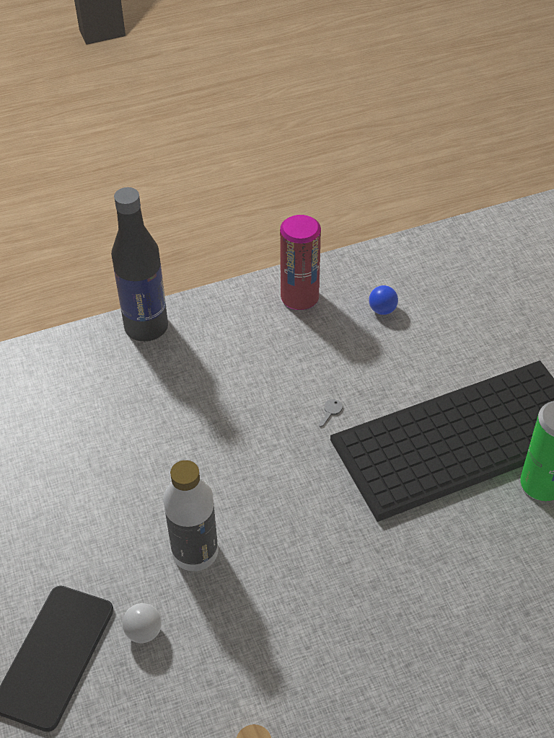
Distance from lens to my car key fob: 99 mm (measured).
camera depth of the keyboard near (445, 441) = 1349 mm
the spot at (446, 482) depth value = 1311 mm
